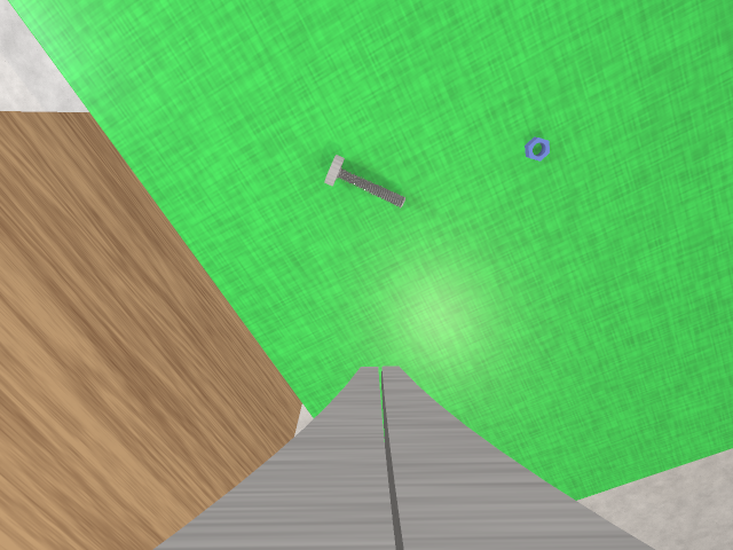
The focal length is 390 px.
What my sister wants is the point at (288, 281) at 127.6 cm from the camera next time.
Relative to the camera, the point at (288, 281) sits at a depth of 43.7 cm.
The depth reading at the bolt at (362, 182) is 37.9 cm.
